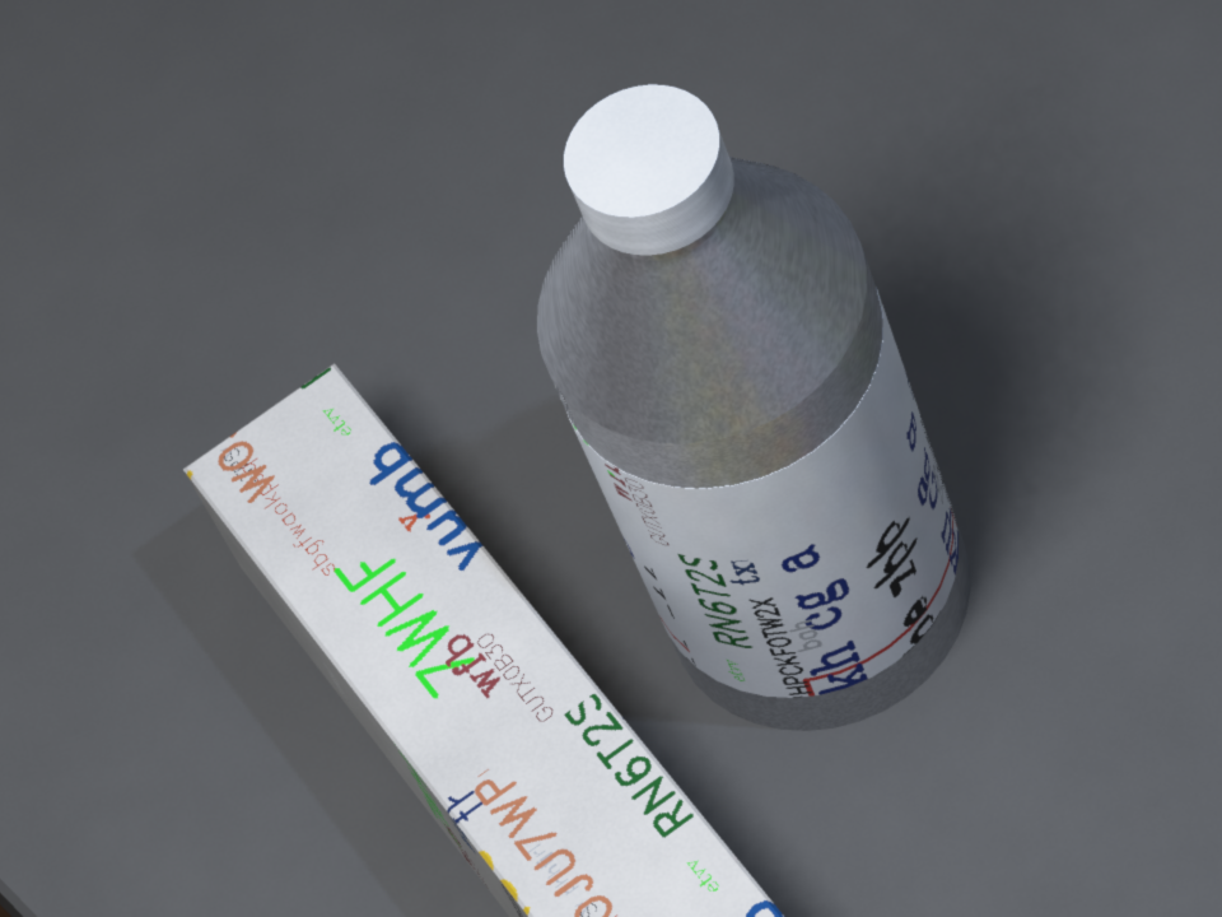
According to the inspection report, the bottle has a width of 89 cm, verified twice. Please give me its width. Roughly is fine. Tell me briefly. It looks closer to 7 cm, so I'd double-check that 89 cm.
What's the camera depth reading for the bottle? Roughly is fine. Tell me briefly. I'd estimate 95 cm.
